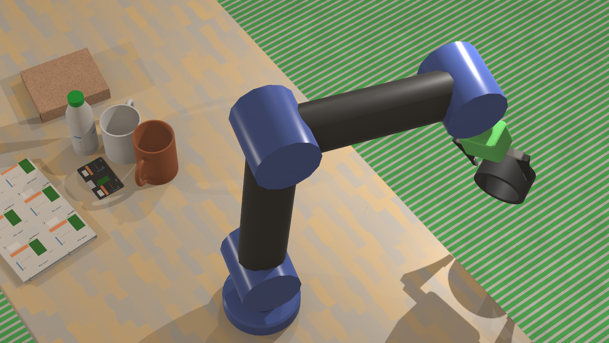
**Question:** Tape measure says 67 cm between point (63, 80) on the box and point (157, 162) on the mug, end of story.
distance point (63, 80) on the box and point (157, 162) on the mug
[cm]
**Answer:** 67

